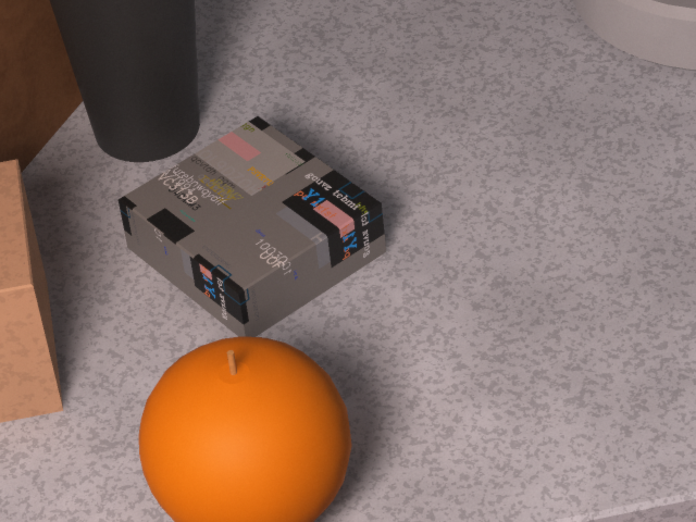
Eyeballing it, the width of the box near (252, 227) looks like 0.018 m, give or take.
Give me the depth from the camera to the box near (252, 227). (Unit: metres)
0.958
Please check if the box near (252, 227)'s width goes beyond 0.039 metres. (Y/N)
Y
